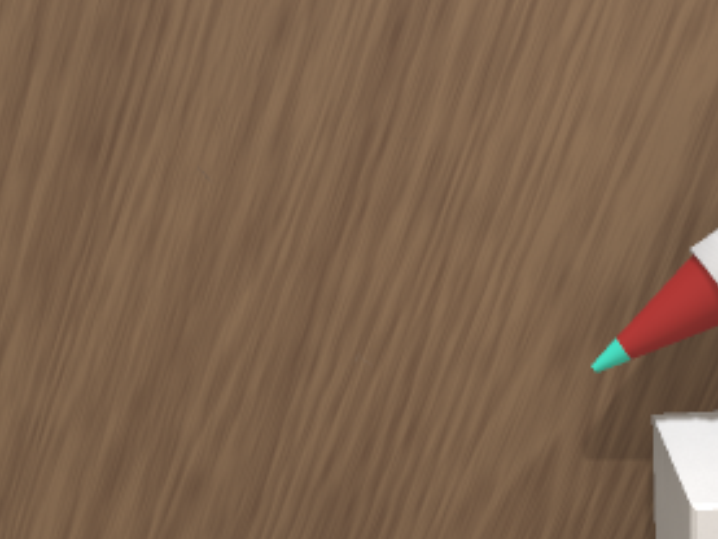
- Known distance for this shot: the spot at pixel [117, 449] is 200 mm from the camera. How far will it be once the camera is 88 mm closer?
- 112 mm
